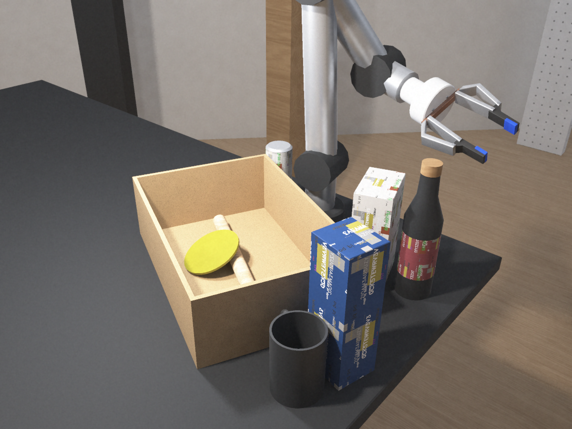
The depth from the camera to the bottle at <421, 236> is 84cm.
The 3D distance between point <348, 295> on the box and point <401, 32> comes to 301.8cm.
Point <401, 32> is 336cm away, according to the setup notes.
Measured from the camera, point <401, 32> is 336cm away.
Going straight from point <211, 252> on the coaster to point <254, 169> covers 21.3cm.
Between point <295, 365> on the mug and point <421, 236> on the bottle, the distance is 29.5cm.
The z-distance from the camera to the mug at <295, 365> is 67.4cm.
